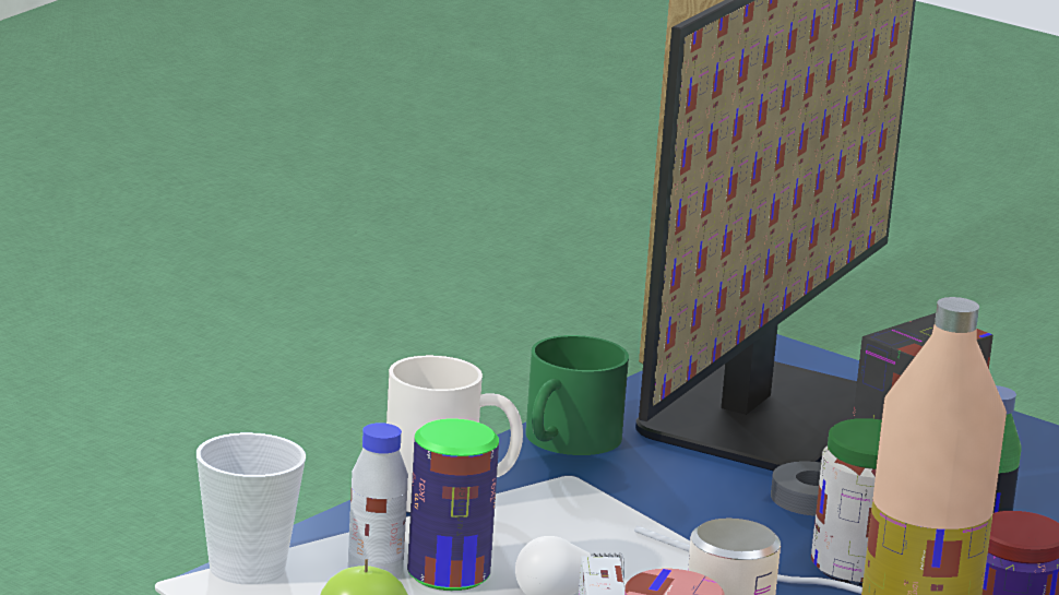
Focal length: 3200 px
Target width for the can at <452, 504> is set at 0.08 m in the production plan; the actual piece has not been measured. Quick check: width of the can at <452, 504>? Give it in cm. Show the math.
Distance ≈ 249.0 cm
Endpoints: (410, 502), (493, 507)
Span in the image = √((493 - 410)² + (507 - 502)²) = 83 px
Actual span = distance · span in the image / focal length = 249.0 · 83 / 3200 = 6.5 cm
